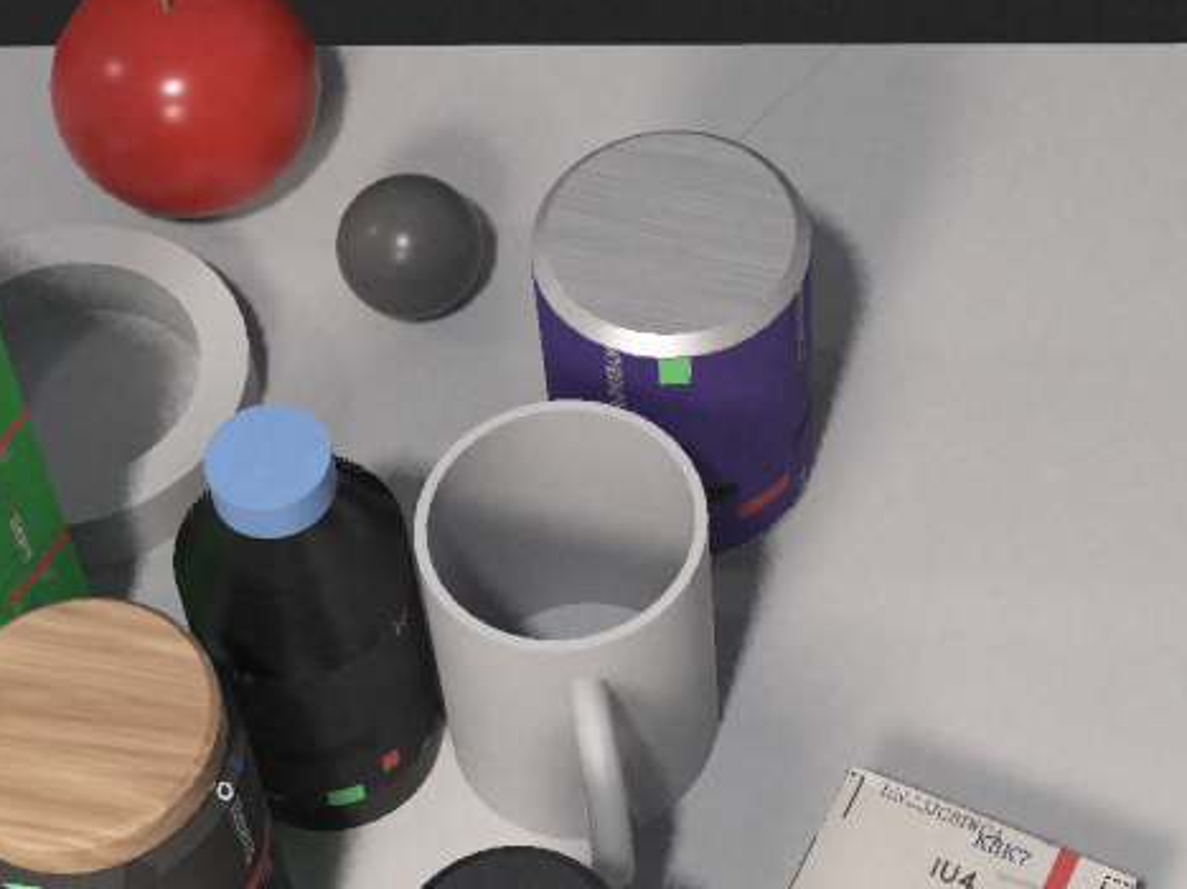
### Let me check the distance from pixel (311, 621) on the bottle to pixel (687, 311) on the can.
0.125 meters

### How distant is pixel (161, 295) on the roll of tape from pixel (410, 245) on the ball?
0.077 meters

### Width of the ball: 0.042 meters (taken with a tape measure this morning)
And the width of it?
0.042 meters

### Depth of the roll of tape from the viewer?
0.985 meters

